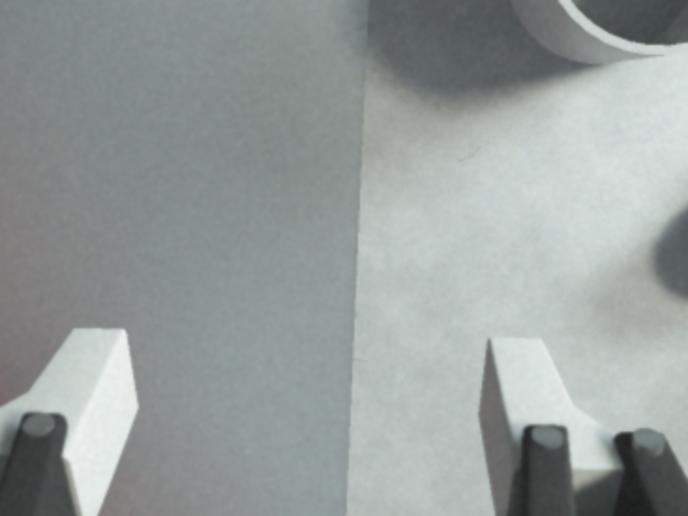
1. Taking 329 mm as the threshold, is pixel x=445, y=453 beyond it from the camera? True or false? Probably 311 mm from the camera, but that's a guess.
true
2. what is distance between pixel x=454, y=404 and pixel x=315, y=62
175 mm
